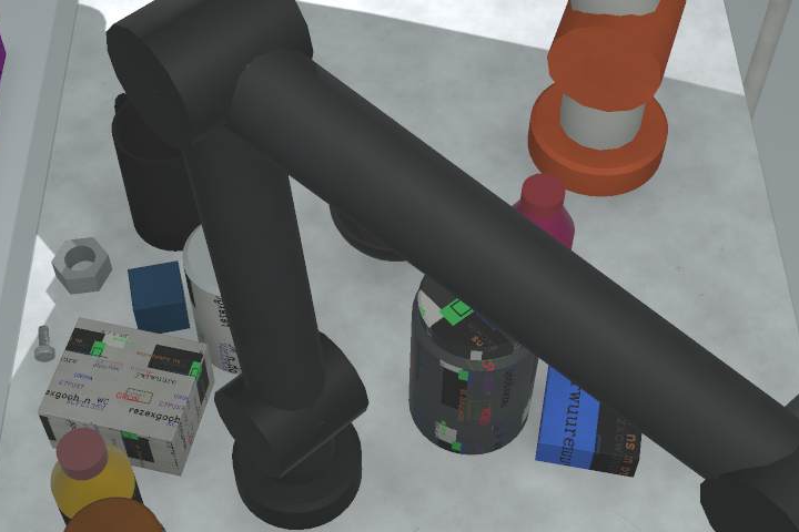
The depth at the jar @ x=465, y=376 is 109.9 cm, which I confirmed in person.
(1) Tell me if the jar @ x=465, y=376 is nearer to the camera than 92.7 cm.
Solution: no
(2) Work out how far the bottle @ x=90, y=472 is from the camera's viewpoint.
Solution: around 104.3 cm
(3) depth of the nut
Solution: around 134 cm
